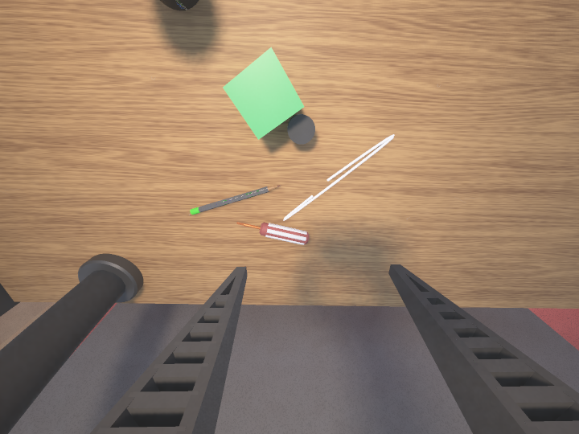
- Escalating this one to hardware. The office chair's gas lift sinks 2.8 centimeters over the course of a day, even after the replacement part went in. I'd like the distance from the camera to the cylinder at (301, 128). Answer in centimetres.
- Approximately 23.7 centimeters.
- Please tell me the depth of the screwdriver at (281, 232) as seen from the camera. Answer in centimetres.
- That's 30.8 centimeters.
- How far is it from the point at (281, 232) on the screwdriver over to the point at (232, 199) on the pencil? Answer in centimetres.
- Around 8.2 centimeters.
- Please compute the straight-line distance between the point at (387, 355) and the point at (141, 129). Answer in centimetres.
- 66.1 centimeters or so.
